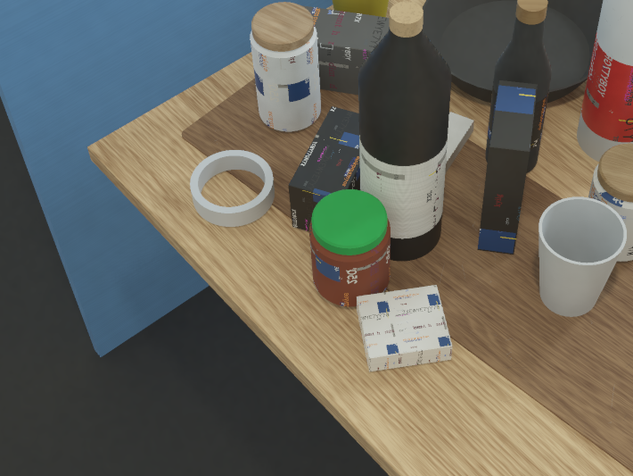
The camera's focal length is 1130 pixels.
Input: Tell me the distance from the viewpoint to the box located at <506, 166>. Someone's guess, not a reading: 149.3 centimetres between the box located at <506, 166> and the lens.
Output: 111 centimetres
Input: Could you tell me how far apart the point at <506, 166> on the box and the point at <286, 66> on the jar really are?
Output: 28.9 centimetres
